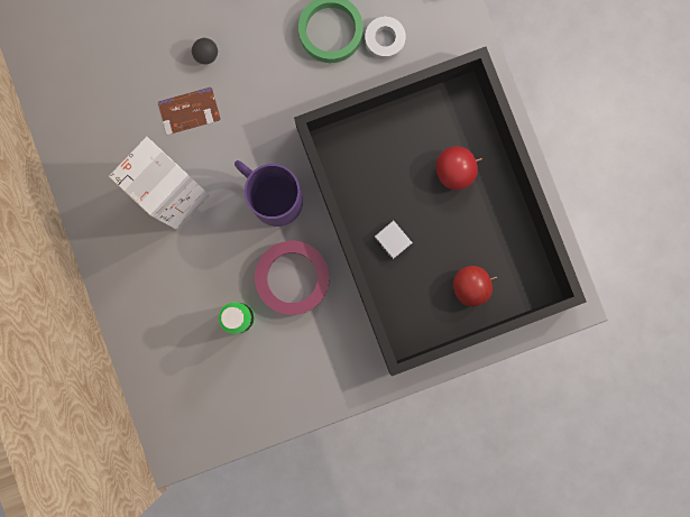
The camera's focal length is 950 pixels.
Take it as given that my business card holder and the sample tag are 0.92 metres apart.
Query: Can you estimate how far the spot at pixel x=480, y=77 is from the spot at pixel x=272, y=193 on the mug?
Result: 0.36 metres
